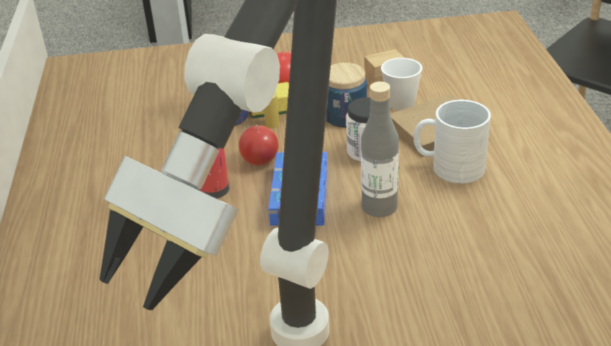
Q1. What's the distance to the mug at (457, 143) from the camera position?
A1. About 138.6 cm.

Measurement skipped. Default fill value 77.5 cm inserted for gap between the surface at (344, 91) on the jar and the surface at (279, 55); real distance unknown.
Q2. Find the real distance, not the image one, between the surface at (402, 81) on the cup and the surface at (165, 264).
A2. About 92.3 cm.

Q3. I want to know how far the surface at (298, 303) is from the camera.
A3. About 110.5 cm.

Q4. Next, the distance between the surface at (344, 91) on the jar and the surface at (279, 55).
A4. About 20.6 cm.

